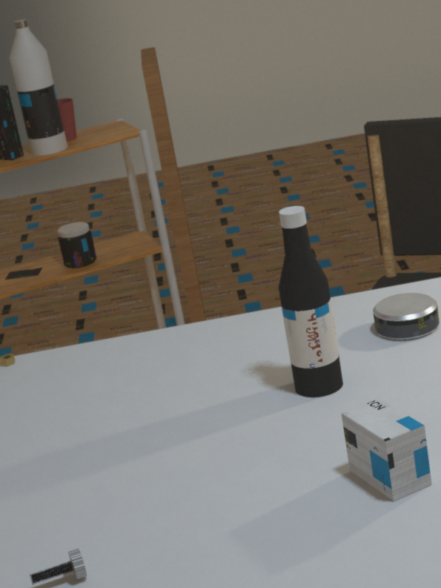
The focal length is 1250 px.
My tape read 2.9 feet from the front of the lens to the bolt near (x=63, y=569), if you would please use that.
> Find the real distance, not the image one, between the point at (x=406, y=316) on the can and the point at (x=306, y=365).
About 0.4 feet
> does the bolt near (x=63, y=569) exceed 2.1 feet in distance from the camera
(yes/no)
Yes
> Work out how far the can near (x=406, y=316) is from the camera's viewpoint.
About 3.8 feet
